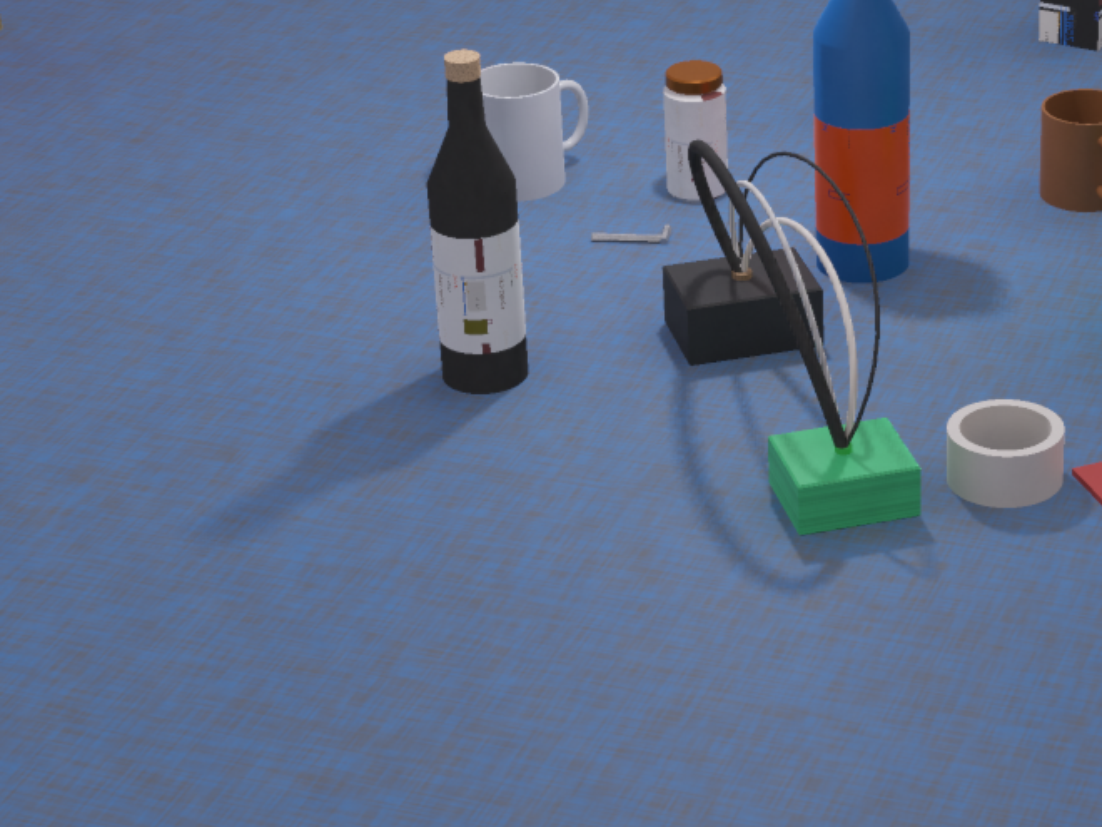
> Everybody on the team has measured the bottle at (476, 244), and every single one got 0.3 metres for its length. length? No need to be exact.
0.3 metres
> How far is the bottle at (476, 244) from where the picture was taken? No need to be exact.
2.6 metres
